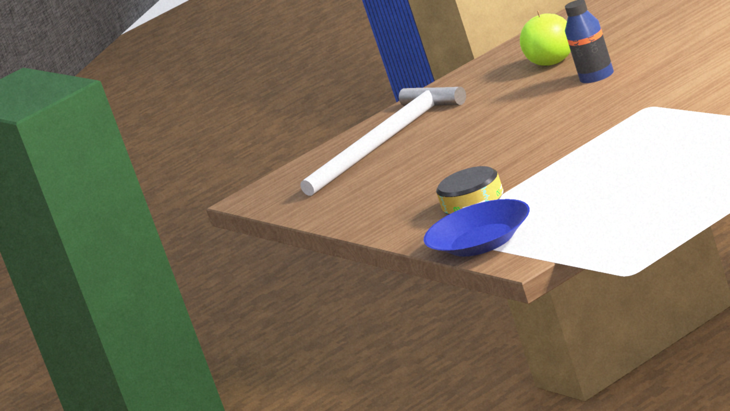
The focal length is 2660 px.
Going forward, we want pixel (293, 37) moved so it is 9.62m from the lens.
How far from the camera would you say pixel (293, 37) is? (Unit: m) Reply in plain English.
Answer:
Around 7.59m.
